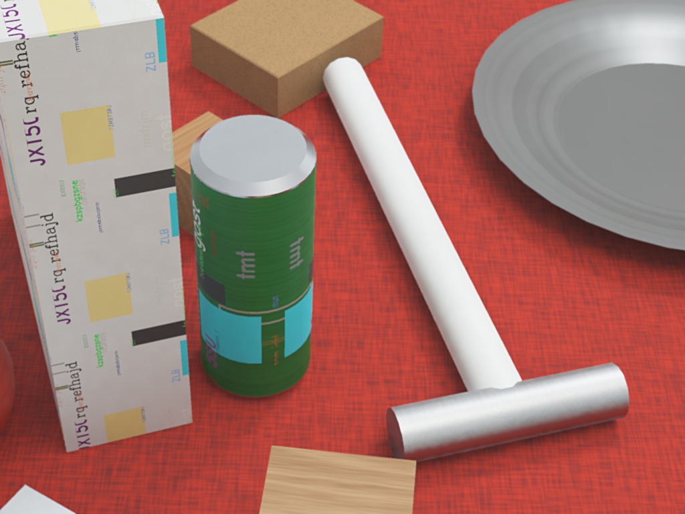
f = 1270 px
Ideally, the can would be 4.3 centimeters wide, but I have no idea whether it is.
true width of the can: 5.2 centimeters
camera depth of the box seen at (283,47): 76.6 centimeters
